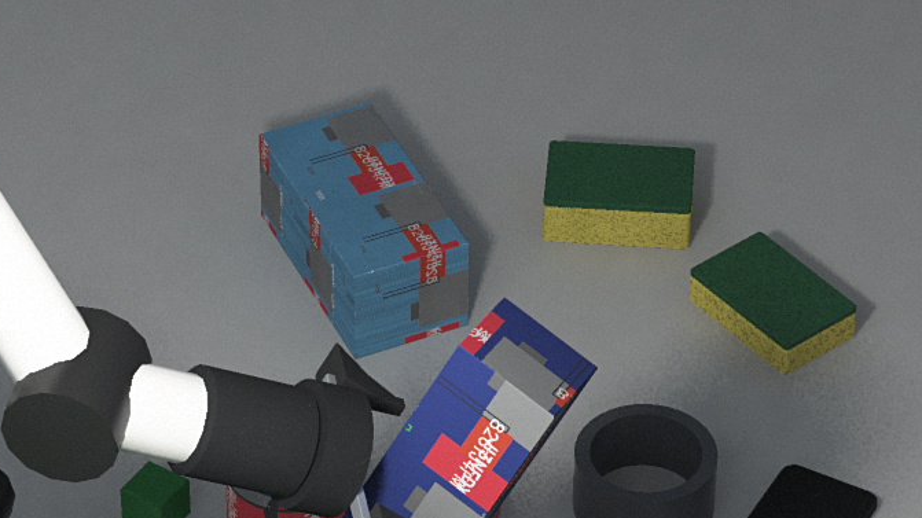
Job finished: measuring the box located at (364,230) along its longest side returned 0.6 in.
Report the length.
About 0.6 feet, going by the photo. Is 0.6 in a typo?
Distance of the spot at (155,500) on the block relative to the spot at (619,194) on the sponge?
About 1.5 feet, straight-line.
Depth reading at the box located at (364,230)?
The depth is 10.4 feet.
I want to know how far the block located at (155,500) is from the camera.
Somewhere near 10 feet.
